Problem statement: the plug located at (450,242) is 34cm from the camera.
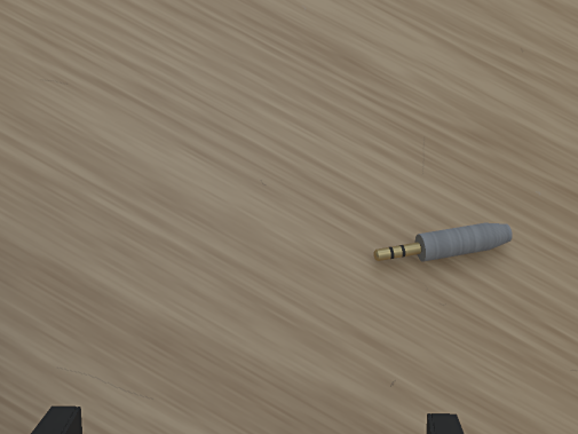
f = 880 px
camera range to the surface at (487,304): 34cm
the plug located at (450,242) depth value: 34cm
